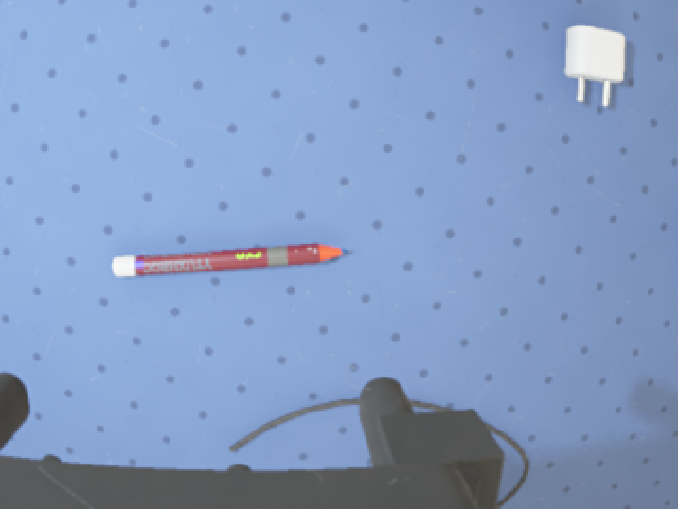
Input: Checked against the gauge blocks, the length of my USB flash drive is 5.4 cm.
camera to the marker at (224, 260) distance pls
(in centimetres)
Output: 32.9 cm
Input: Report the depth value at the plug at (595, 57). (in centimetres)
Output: 31.6 cm
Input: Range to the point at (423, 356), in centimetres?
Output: 36.6 cm
